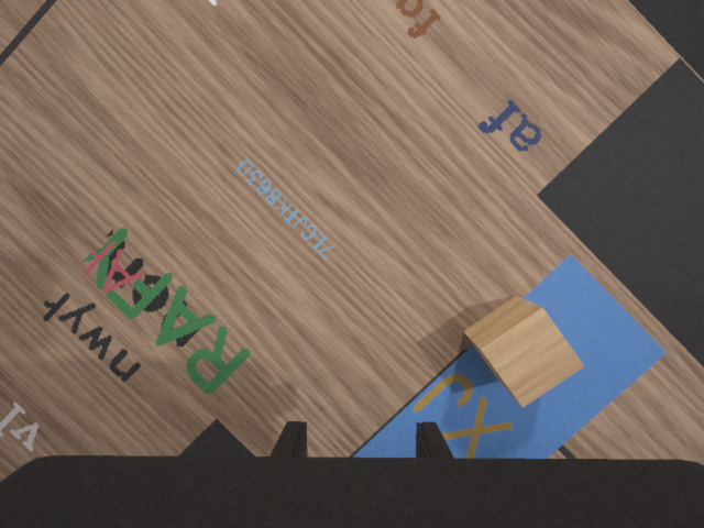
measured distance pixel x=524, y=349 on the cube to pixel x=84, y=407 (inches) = 7.8
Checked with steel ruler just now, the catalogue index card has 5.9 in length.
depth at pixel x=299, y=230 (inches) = 7.1
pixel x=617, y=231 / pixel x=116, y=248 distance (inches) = 8.7
